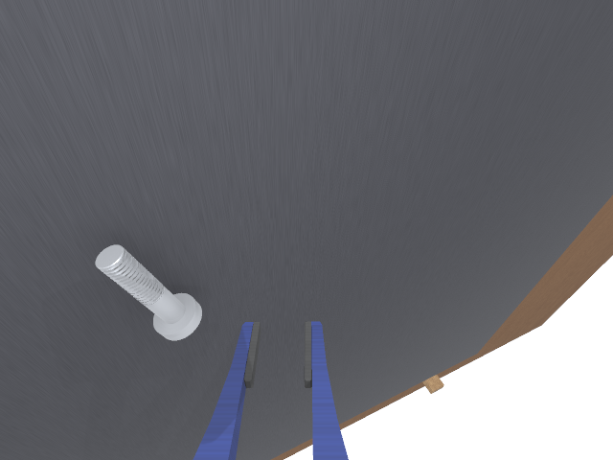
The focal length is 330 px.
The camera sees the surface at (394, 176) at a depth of 187mm.
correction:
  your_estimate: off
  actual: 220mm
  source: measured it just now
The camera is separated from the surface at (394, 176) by 220mm.
